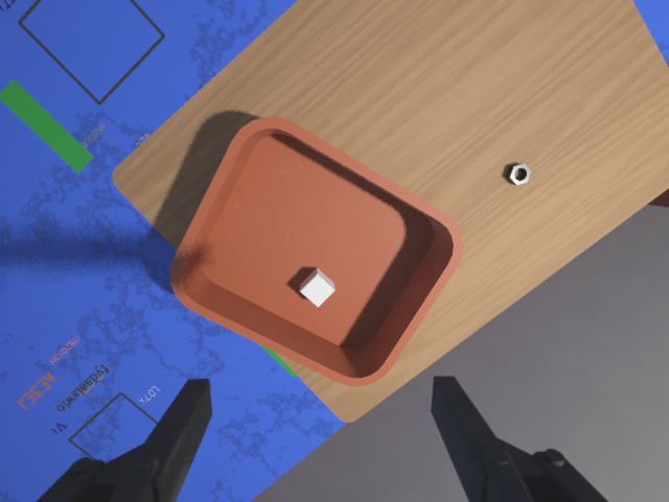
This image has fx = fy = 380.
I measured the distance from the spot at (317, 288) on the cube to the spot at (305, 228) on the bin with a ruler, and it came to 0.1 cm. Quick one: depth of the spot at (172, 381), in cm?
around 35.6 cm
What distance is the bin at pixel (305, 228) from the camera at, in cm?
around 32.6 cm
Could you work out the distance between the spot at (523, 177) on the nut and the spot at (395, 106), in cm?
around 12.6 cm
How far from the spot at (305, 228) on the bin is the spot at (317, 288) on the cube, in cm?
0.1 cm can't be right. It looks like about 5.2 cm.
